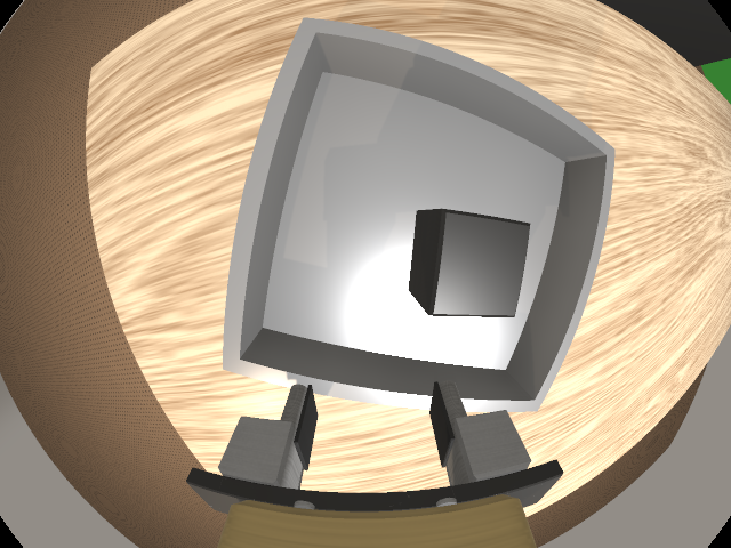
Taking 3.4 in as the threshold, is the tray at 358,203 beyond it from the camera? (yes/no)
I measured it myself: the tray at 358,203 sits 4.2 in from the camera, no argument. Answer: Yes
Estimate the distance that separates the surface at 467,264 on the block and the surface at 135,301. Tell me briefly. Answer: Straight line: 6.3 in.
